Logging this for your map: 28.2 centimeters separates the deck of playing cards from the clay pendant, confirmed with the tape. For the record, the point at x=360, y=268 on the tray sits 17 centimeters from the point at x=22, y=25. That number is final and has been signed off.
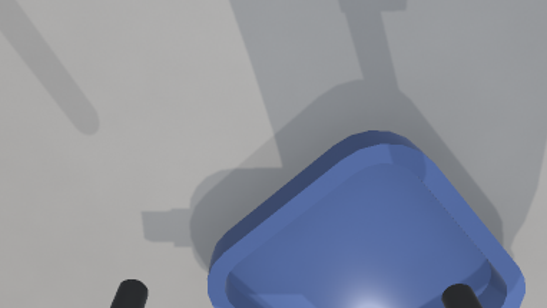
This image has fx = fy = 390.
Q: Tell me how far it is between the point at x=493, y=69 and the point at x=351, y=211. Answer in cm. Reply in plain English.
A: Taking depth into account, the point at x=493, y=69 and the point at x=351, y=211 are 7.7 centimeters apart.
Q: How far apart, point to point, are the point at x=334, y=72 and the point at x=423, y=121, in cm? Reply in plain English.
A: The point at x=334, y=72 and the point at x=423, y=121 are 4.2 centimeters apart.
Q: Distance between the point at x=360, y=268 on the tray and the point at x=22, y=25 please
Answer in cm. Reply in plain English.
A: Straight-line distance, the point at x=360, y=268 on the tray to the point at x=22, y=25: 17 centimeters.
